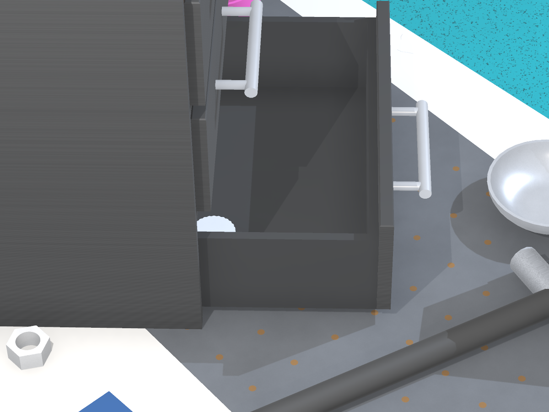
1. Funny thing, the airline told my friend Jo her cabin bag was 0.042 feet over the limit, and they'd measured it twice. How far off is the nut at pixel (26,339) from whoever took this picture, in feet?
That's 5.1 feet.
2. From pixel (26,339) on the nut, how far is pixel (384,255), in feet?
1 foot or so.
